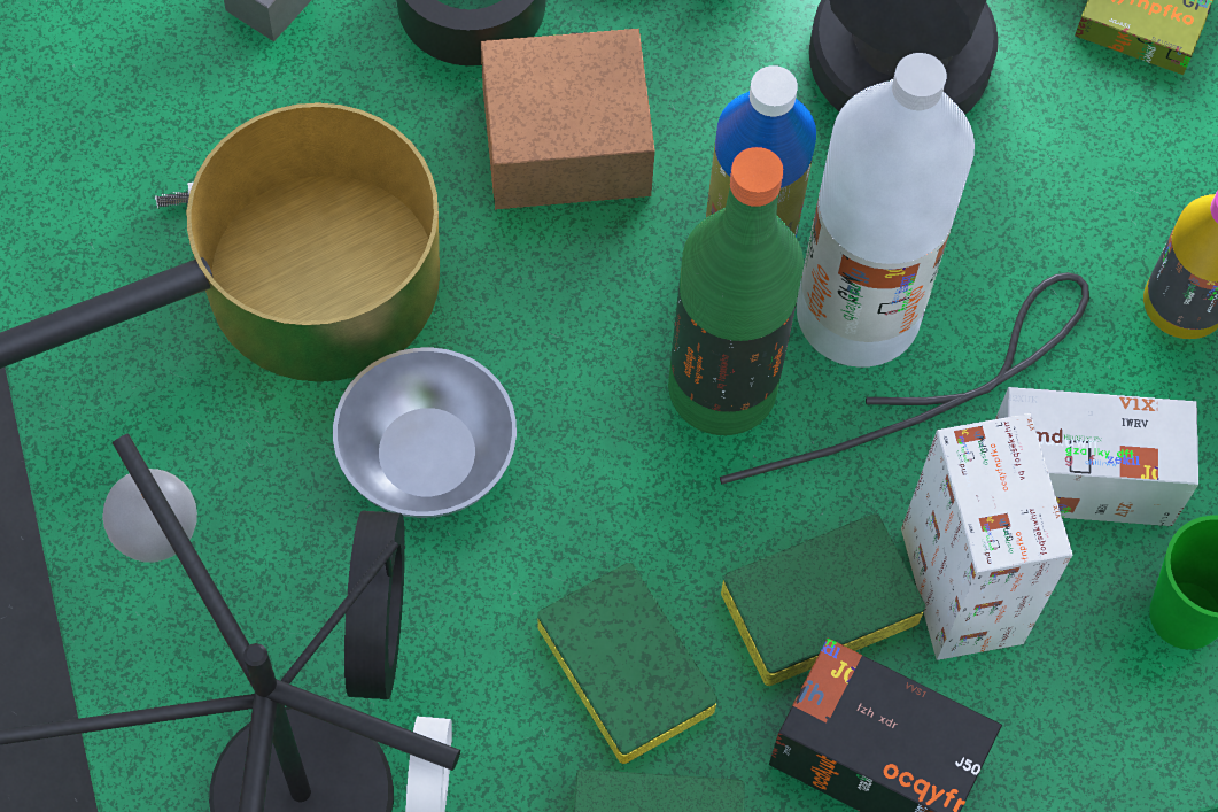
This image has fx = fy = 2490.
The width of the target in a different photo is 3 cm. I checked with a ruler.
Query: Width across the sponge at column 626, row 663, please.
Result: about 8 cm
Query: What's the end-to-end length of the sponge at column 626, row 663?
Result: about 12 cm
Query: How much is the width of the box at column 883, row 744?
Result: about 12 cm
